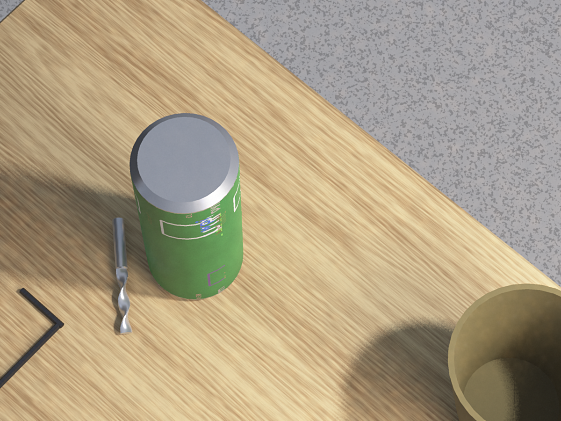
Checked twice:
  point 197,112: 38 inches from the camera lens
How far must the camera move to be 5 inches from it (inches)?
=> It works out to 33 inches.
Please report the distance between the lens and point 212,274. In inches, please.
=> 35 inches.
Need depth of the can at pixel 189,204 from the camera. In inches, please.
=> 31.5 inches.
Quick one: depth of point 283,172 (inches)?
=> The depth is 37.5 inches.
